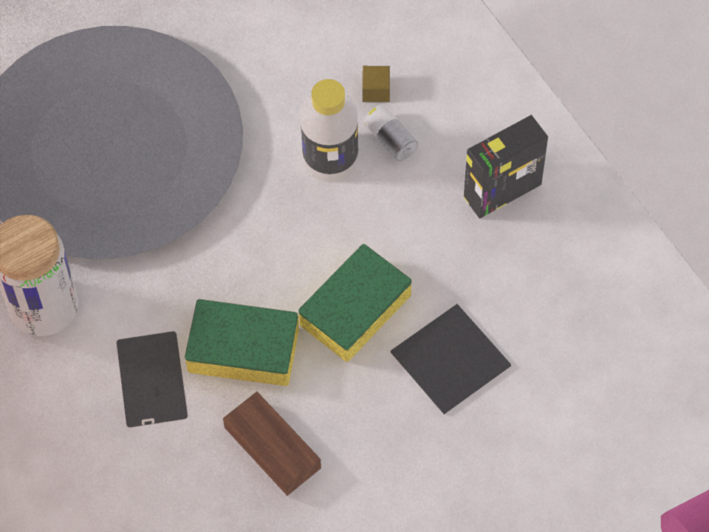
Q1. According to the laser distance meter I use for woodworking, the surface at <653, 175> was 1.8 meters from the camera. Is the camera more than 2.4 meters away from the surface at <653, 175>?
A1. no

